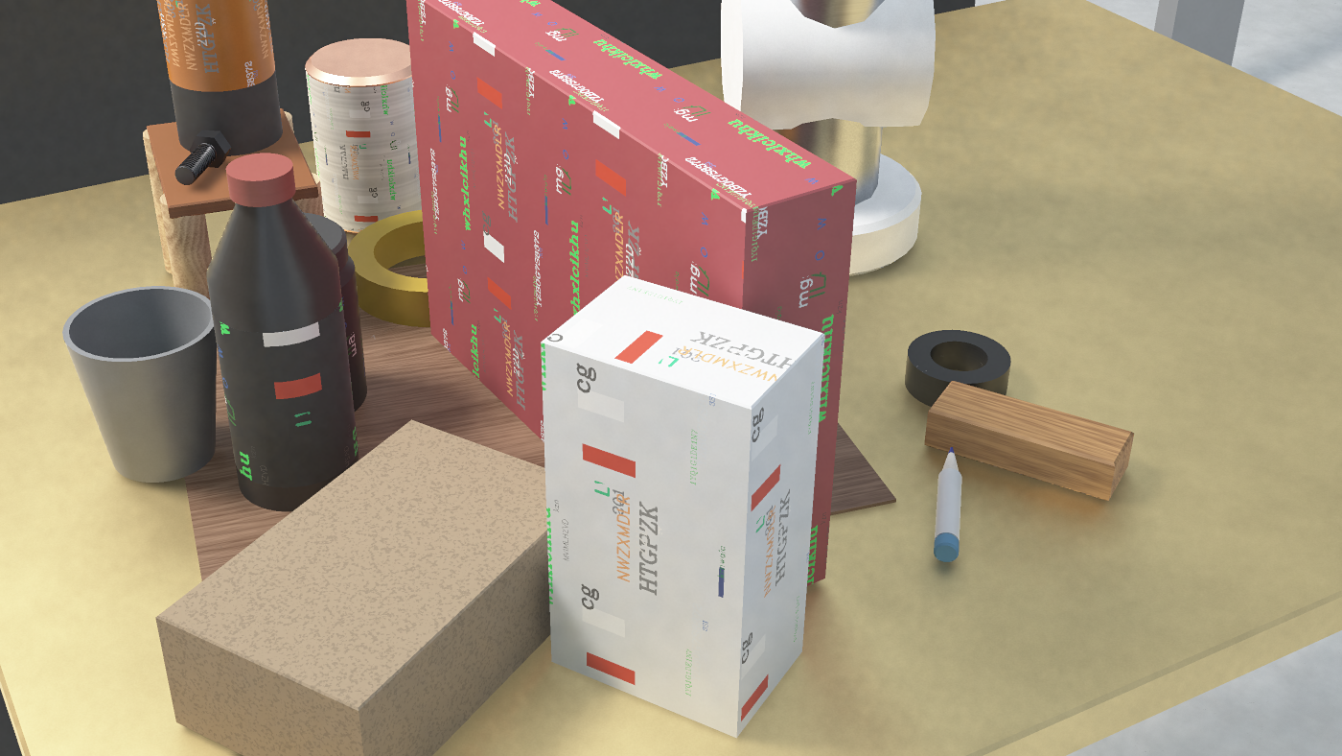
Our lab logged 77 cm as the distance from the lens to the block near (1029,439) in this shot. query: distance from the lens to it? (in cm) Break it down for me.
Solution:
Distance from the camera ≈ 77.0 cm, as given
So the depth is 77.0 cm.
